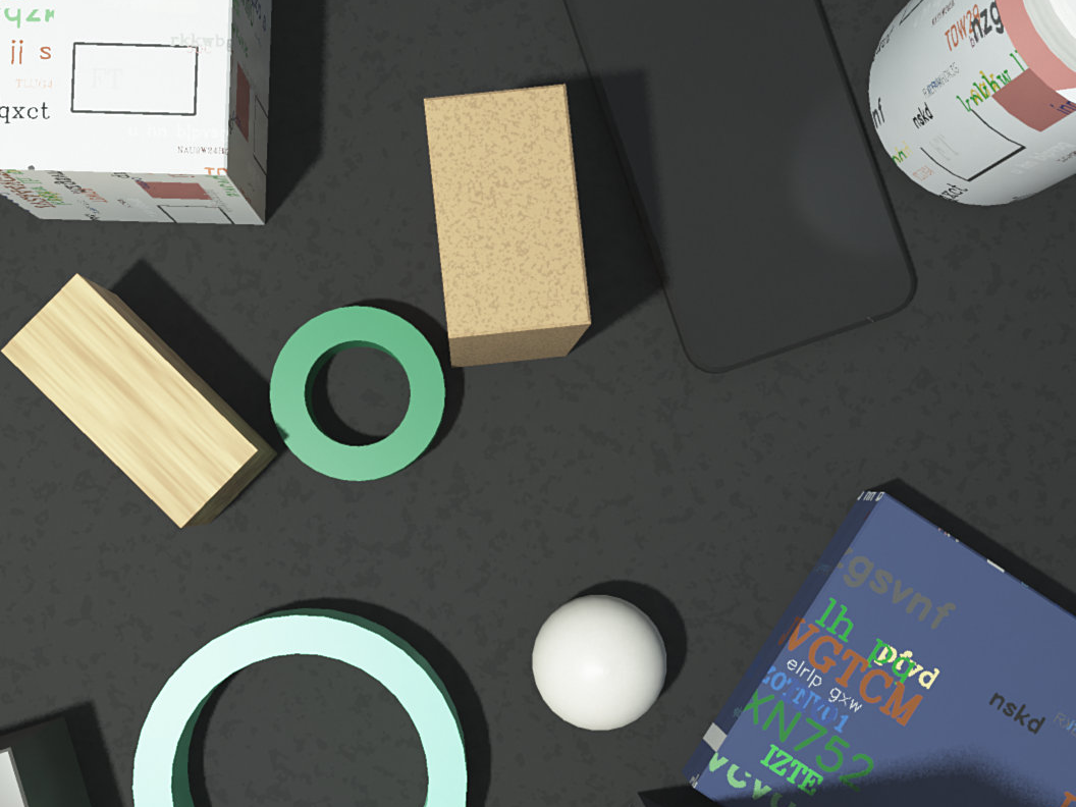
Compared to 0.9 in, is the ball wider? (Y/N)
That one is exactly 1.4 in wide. Y
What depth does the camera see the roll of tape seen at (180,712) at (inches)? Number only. 14.7
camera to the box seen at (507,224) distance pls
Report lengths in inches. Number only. 12.5
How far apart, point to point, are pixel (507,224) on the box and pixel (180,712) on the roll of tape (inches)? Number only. 6.4
